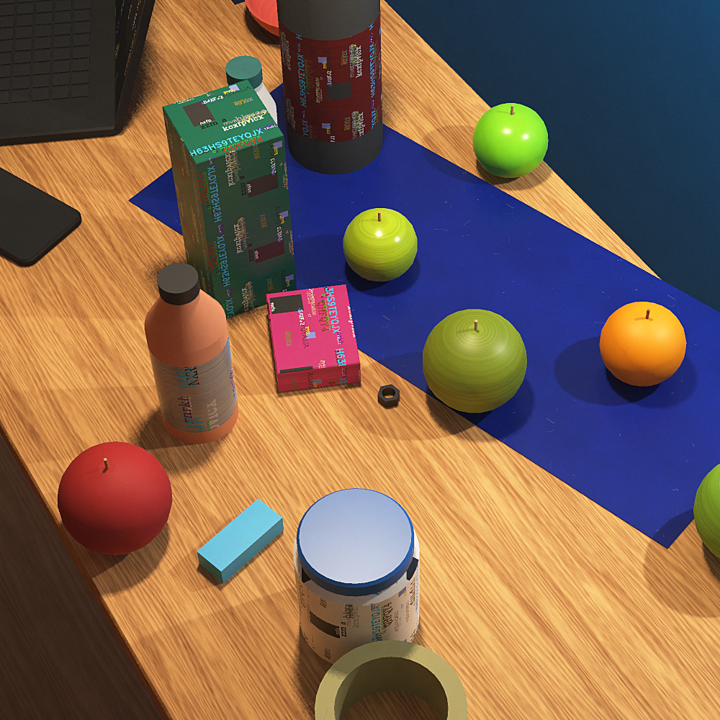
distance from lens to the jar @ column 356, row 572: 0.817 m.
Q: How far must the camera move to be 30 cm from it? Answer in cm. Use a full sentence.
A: That comes to 51.7 cm.
